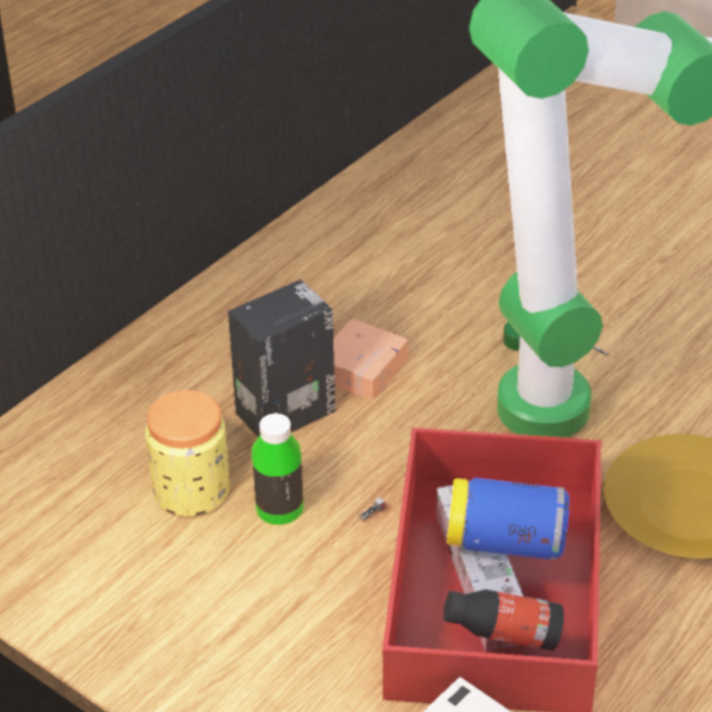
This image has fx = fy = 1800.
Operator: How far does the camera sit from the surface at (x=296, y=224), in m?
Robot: about 2.3 meters
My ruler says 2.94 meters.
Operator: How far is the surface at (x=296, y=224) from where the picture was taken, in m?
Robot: 2.94 meters
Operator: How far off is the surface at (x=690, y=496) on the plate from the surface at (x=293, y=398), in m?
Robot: about 0.57 meters
